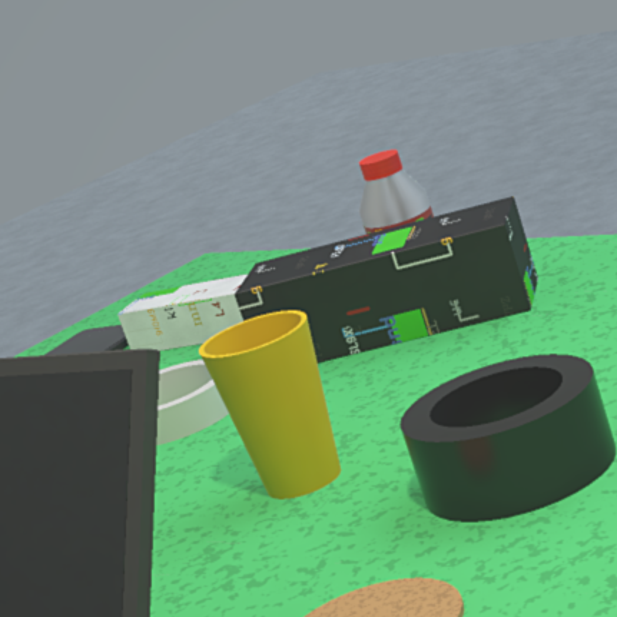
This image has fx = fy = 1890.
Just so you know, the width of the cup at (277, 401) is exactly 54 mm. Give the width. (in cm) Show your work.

Real span ~ 5.4 cm (as stated)
There's nothing to calculate: the width is 5.4 cm.
